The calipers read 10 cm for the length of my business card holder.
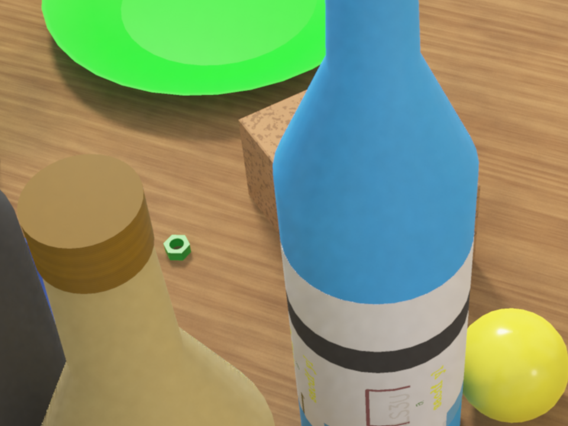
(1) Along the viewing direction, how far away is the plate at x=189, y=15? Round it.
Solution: 80 cm
